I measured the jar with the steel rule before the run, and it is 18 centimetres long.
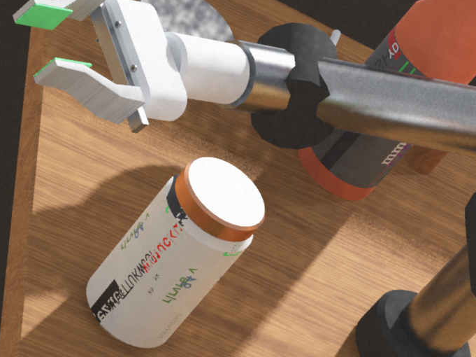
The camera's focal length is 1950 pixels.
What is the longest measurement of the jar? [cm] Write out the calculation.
Physical span ≈ 18.0 cm (your figure)
No estimate is needed, so the answer is 18.0 cm.
